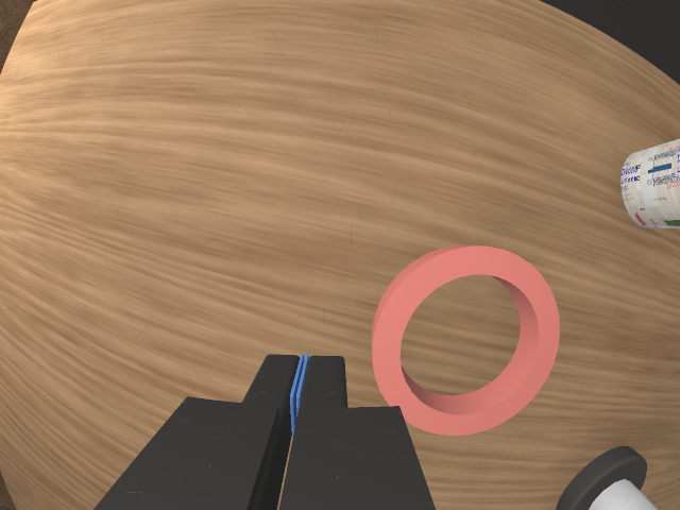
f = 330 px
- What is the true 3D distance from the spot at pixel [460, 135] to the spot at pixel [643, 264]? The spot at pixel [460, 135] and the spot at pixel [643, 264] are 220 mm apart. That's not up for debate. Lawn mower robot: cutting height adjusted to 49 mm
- 220 mm
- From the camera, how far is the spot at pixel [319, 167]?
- Approximately 241 mm
